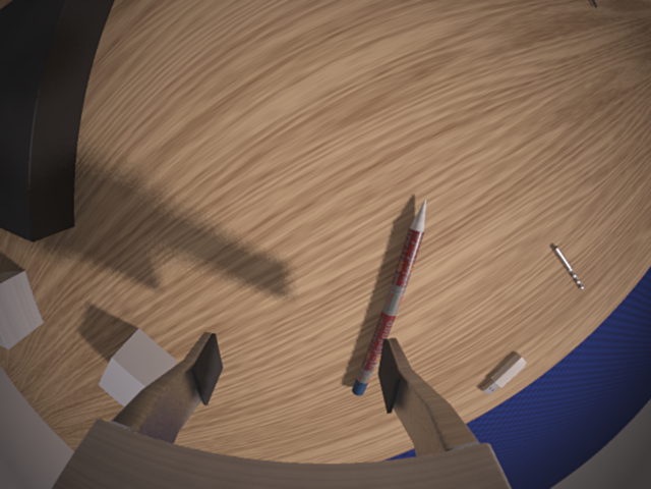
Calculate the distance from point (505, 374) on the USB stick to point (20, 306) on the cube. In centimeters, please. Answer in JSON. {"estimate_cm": 44}
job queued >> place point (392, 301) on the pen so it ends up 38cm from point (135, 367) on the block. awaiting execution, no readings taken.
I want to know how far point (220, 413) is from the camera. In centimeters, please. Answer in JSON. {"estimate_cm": 19}
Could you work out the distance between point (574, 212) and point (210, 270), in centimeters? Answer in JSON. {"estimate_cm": 26}
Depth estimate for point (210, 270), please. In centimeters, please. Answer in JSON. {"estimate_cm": 16}
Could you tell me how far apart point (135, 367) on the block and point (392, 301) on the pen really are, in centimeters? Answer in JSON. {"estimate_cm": 17}
